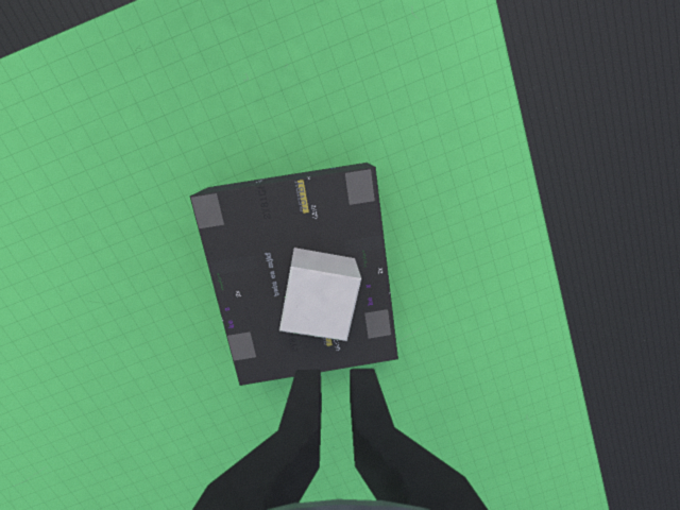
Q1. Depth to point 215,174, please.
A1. Approx. 242 mm.

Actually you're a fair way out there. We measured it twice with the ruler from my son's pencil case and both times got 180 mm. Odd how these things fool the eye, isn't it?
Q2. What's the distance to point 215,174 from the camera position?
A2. 180 mm.

